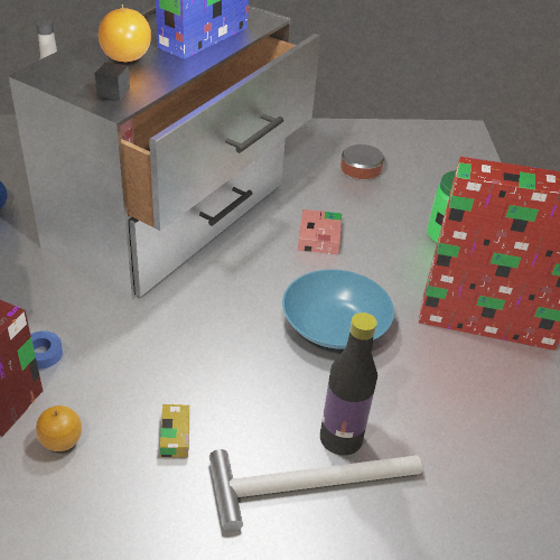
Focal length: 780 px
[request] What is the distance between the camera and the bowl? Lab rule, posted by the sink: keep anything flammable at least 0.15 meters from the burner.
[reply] Roughly 1.284 meters from the viewpoint.
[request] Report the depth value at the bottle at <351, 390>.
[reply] 0.98 meters or so.
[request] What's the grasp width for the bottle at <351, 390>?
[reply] Close to 0.057 meters.
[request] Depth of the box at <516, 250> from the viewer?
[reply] Somewhere near 1.111 meters.
